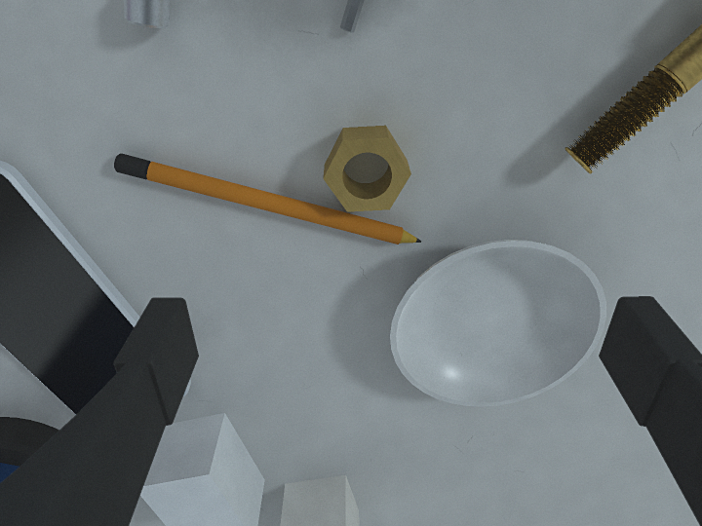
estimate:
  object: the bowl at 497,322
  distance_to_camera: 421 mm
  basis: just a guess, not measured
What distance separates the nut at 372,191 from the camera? 218 mm
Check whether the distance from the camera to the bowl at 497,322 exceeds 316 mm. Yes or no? no
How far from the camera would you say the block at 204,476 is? 273 mm
